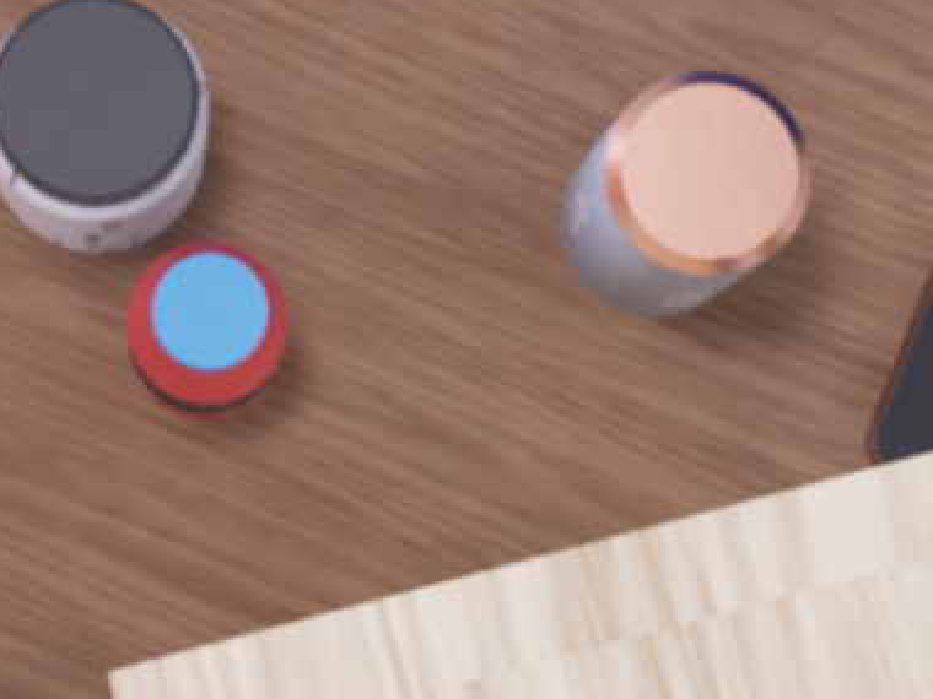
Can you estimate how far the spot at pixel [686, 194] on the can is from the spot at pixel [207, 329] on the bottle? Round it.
Looks like 13 centimeters.

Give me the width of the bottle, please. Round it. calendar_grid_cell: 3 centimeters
Just about 4 centimeters.

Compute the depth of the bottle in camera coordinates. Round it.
It's 116 centimeters away.

